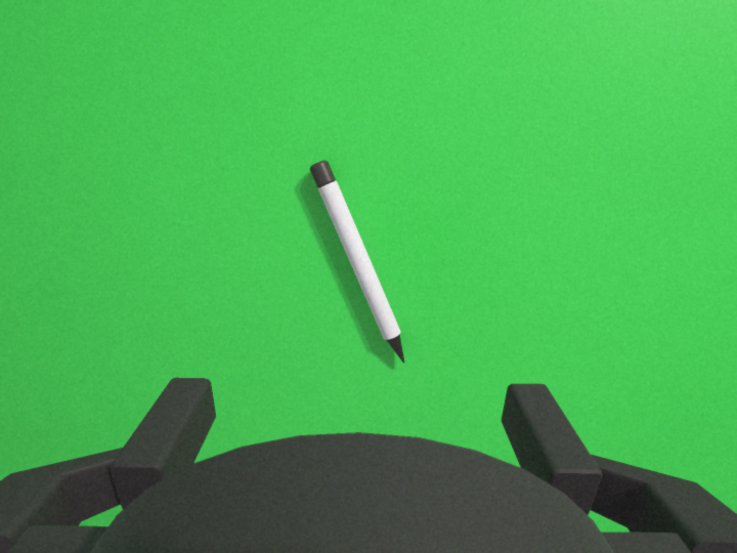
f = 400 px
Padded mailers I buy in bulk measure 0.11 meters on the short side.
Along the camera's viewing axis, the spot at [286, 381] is 0.225 meters out.
